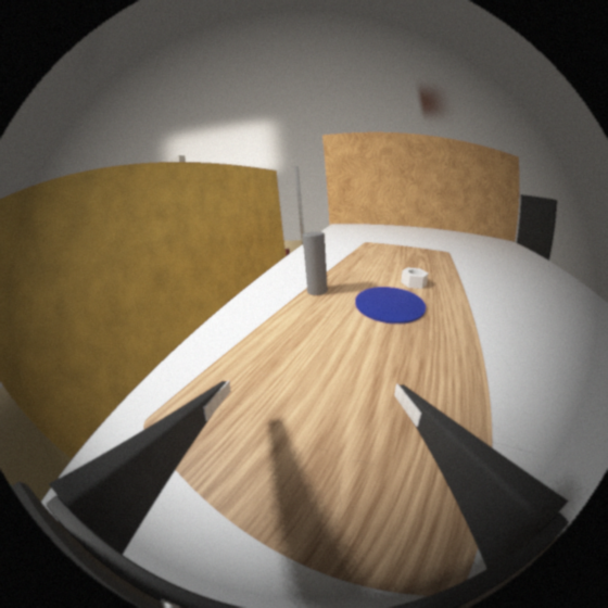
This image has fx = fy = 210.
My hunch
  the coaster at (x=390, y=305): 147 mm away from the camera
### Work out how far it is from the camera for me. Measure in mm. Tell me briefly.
Somewhere near 260 mm.

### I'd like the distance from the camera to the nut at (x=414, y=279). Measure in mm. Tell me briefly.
Around 301 mm.

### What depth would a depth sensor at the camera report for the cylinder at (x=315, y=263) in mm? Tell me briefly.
About 287 mm.

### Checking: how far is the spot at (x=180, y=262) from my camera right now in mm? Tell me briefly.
511 mm, roughly.

